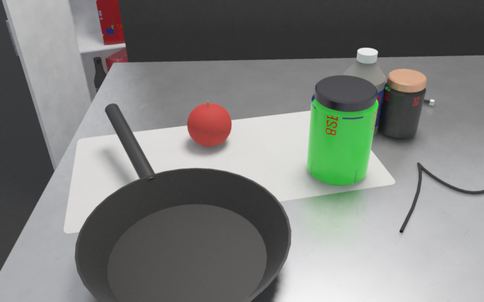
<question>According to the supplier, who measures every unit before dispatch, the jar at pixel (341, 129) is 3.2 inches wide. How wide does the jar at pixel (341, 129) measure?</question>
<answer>3.2 inches.</answer>
